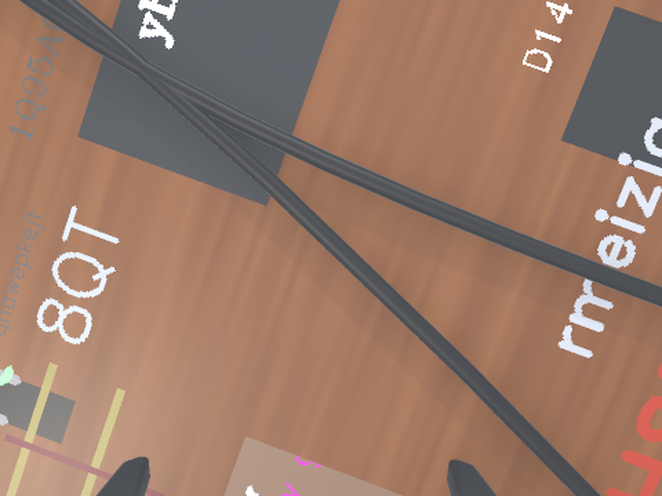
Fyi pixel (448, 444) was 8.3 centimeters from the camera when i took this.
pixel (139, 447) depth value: 8.4 centimeters
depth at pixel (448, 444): 8.3 centimeters
